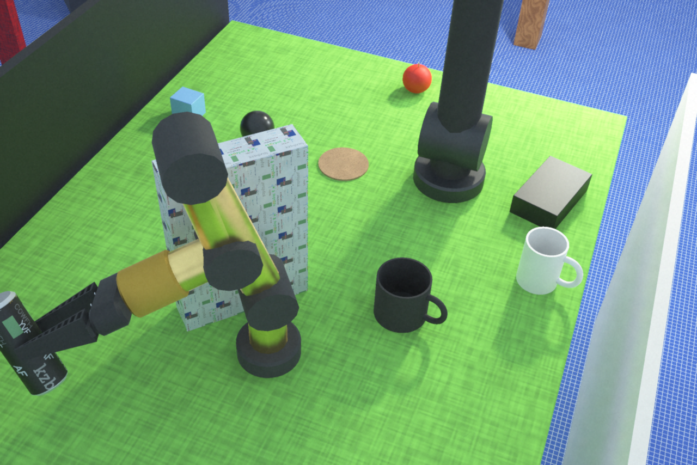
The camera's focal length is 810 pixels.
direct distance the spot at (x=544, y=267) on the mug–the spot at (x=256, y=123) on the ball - 0.6 m
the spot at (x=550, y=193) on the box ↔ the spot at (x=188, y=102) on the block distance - 0.71 m
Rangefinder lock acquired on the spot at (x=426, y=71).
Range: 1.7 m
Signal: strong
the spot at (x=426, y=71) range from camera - 1.7 m
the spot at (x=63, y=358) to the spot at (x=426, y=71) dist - 0.93 m
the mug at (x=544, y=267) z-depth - 1.29 m
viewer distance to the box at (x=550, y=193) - 1.45 m
